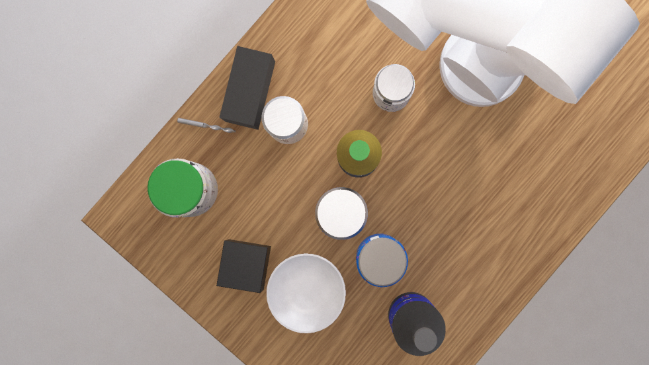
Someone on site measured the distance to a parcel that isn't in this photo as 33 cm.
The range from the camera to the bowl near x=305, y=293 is 157 cm.
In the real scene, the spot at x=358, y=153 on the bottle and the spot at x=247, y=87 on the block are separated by 23 cm, point to point.
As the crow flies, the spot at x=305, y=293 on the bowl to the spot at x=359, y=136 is 29 cm.
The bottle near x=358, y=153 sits 141 cm from the camera.
